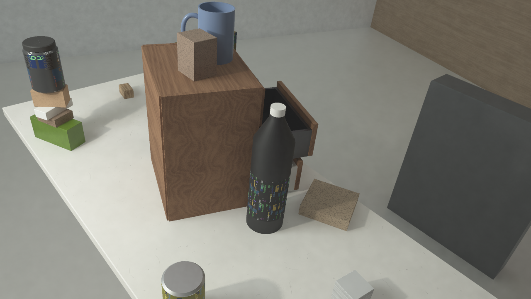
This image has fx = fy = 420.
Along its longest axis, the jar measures 14 cm.
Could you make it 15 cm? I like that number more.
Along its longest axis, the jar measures 14 cm.
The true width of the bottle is 9 cm.
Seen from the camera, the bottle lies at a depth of 86 cm.
